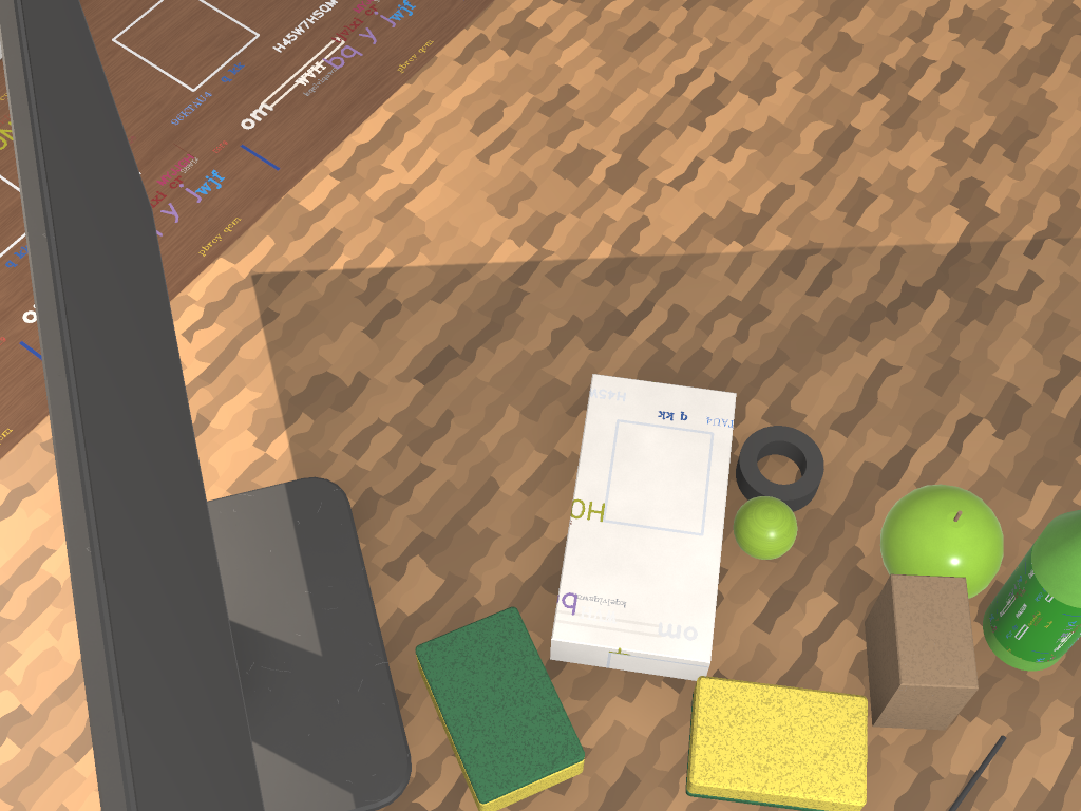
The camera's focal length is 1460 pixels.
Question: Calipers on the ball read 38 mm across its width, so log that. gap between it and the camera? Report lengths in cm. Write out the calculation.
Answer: Actual span = 3.8 cm, as given
Endpoints: (734, 527), (796, 527)
Span in pixels = 796 - 734 = 62 px
Depth = focal length * actual span / span in pixels = 1460 * 3.8 / 62 = 89.5 cm
